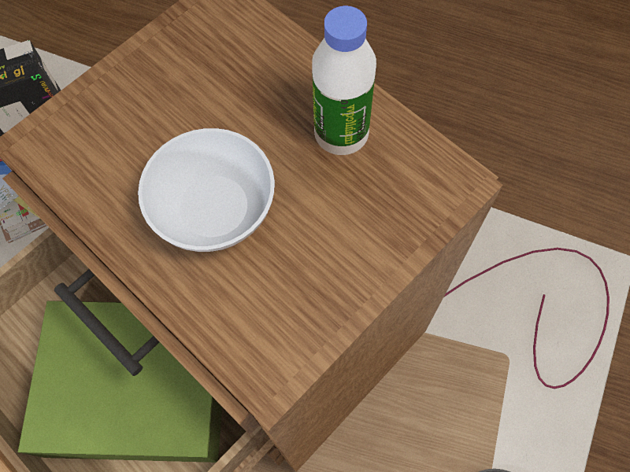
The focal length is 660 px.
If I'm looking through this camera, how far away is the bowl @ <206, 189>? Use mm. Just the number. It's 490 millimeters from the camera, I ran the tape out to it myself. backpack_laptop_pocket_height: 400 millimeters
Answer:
490
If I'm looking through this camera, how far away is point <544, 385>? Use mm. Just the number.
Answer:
845
